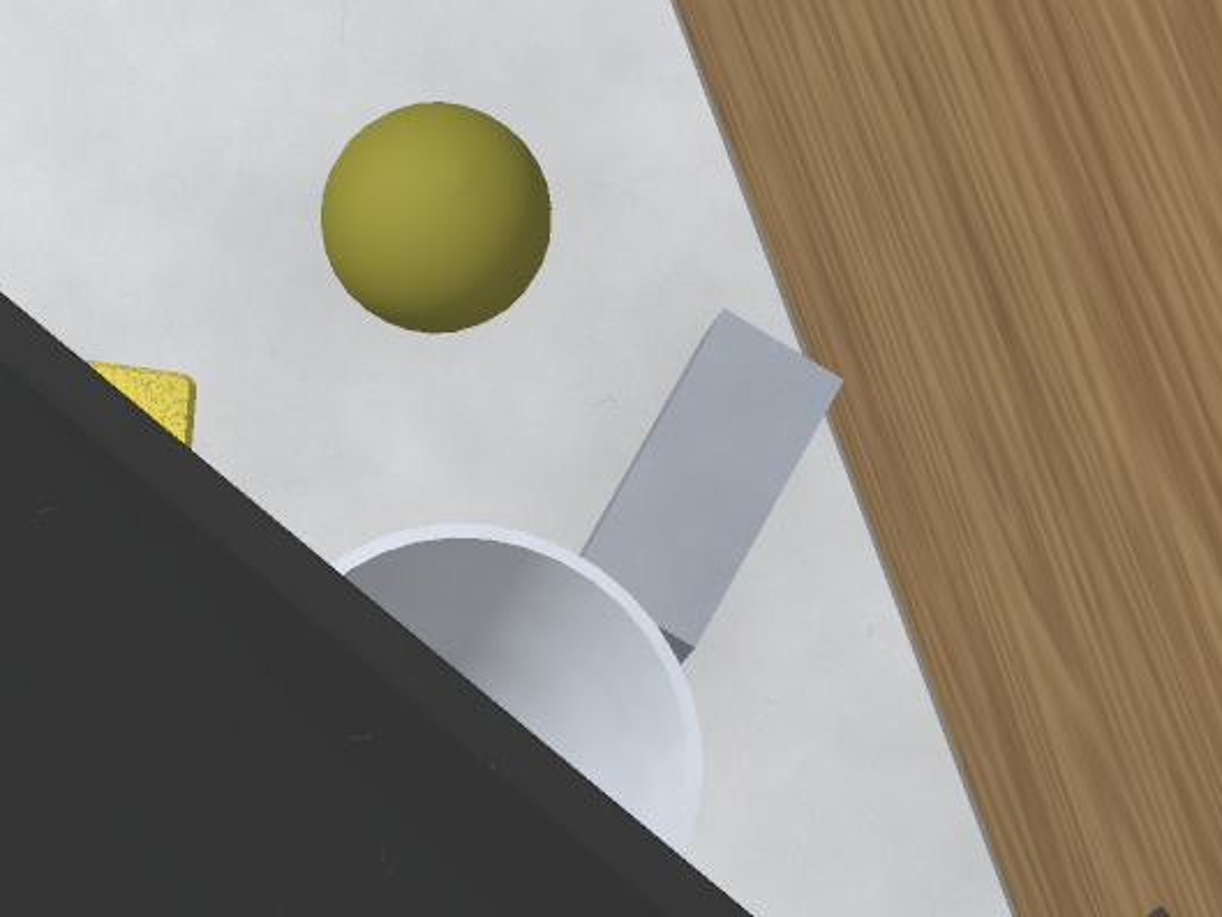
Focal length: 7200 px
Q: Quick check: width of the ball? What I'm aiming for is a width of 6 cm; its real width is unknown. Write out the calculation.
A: Depth: about 151.1 cm
Edges: (322, 217), (550, 217)
Size in the image = 550 - 322 = 228 px
Real size = depth * size in the image / focal length = 151.1 * 228 / 7200 = 4.8 cm
